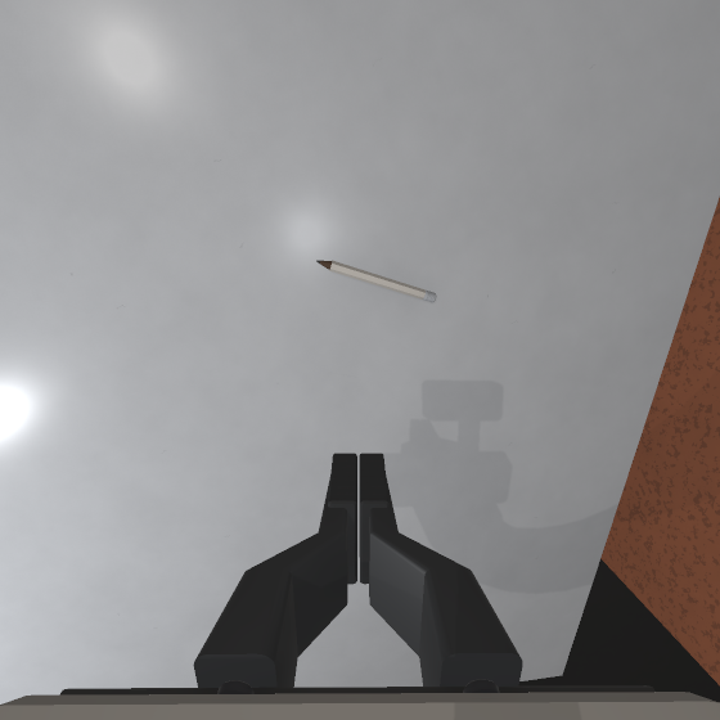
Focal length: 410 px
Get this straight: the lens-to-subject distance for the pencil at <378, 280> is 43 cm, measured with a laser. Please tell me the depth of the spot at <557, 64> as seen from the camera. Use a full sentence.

Relative to the camera, the spot at <557, 64> sits at a depth of 40.3 cm.

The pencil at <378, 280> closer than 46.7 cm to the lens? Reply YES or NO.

YES

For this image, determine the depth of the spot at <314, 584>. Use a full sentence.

The spot at <314, 584> sits 11.5 cm from the camera.

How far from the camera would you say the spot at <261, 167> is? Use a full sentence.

The z-distance from the camera to the spot at <261, 167> is 38.6 cm.

